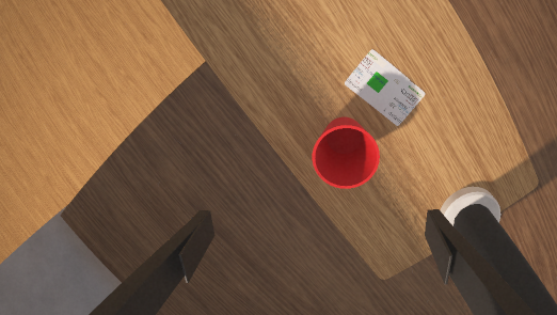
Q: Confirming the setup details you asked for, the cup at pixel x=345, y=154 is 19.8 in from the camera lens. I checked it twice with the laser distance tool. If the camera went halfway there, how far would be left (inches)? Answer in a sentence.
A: It works out to 9.9 in.
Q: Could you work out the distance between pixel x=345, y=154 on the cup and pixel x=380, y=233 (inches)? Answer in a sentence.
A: I get 5.9 in.
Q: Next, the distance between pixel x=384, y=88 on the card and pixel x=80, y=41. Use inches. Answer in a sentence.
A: I get 66.1 in.
